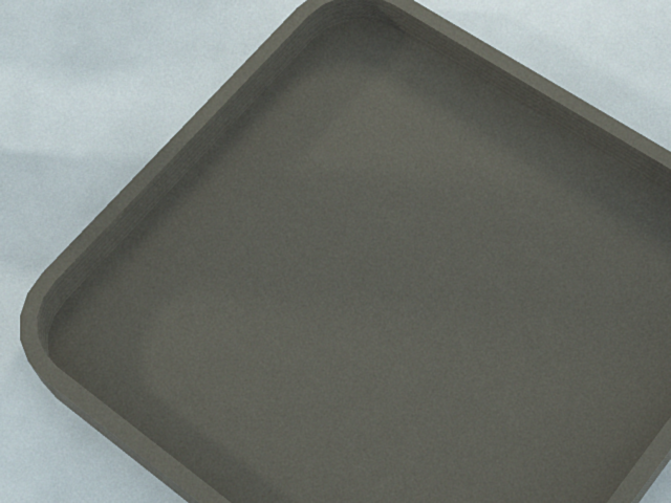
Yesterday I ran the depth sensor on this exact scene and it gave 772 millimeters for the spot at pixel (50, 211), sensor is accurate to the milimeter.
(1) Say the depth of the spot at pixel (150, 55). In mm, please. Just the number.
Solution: 813
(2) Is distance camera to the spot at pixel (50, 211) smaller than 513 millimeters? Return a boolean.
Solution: false
